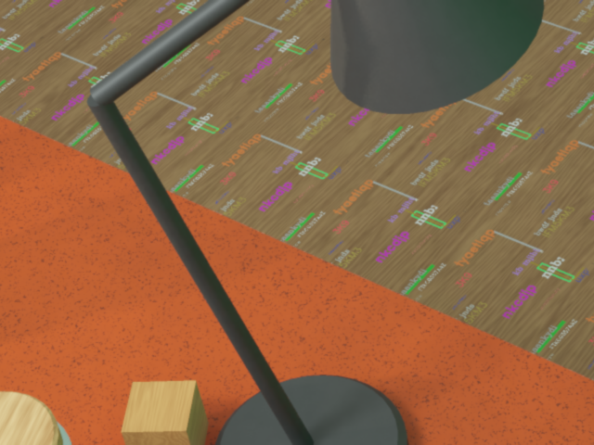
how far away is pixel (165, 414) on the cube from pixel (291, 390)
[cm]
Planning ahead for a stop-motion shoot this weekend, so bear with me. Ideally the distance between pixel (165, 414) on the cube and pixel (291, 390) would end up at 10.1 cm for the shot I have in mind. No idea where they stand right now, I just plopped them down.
8 cm
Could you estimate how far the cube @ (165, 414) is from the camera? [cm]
116.4 cm
